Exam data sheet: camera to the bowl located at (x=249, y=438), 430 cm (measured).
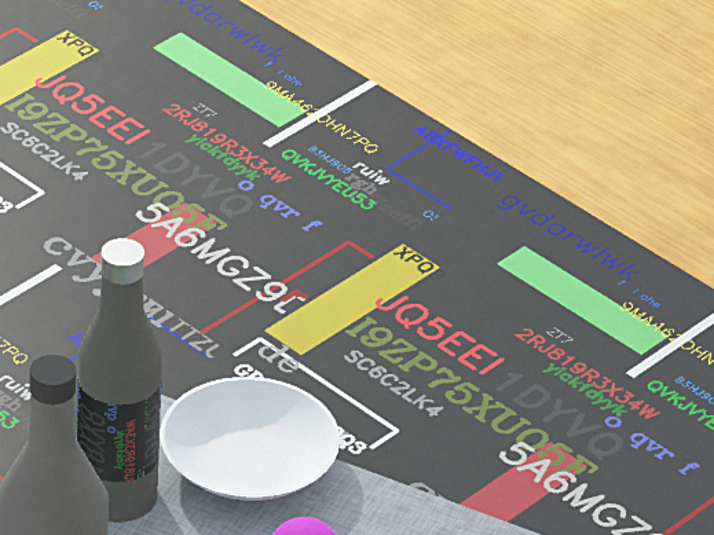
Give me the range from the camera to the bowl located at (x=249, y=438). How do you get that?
Depth ≈ 430.0 cm, as given
There's nothing to calculate: the depth is 430.0 cm.
